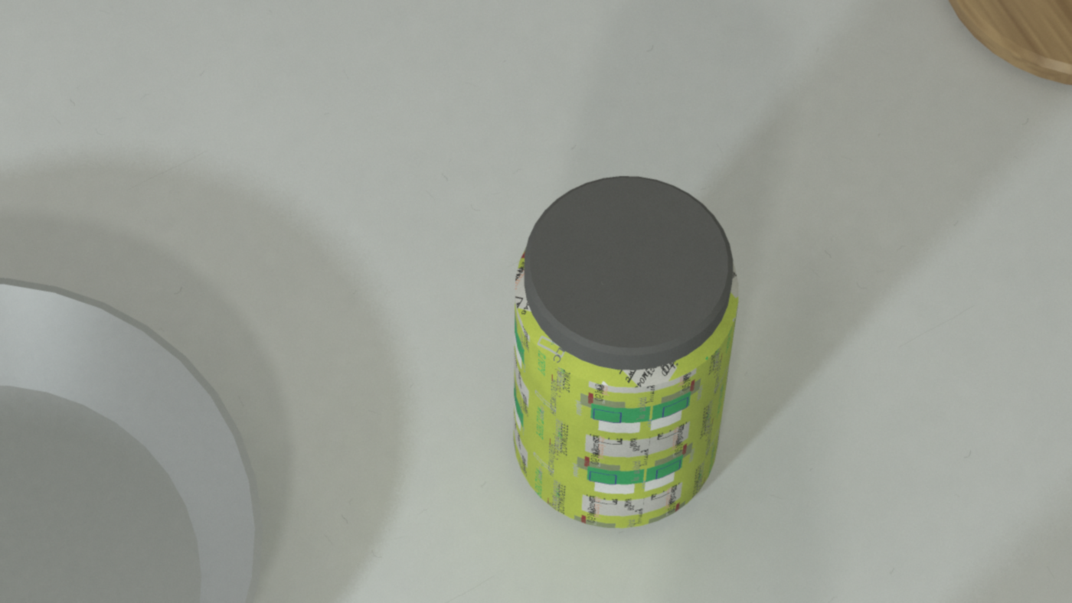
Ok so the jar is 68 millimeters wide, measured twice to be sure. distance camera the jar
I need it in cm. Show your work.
Actual size = 6.8 cm (as stated)
Endpoints: (515, 350), (731, 353)
Size in the image = sqrt((731 - 515)**2 + (353 - 350)**2) = 216 px
Focal length ~ 2850 px
Depth = focal length * actual size / size in the image = 2850 * 6.8 / 216 = 89.7 cm
